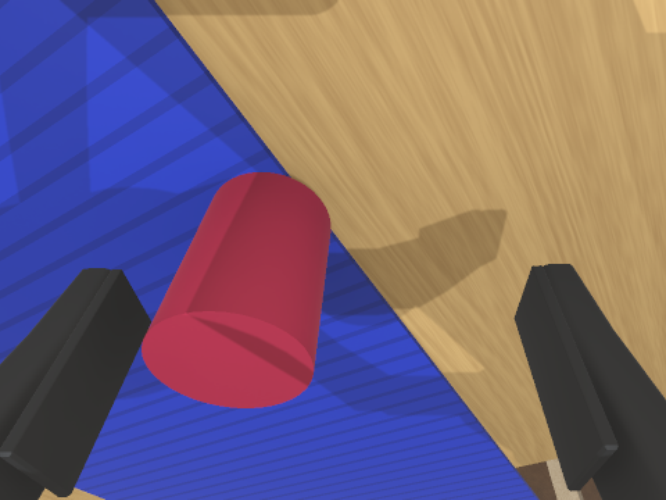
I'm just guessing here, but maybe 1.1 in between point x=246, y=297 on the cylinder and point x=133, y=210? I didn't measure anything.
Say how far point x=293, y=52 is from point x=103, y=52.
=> About 1.5 in apart.
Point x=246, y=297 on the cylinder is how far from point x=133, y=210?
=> 2.3 in
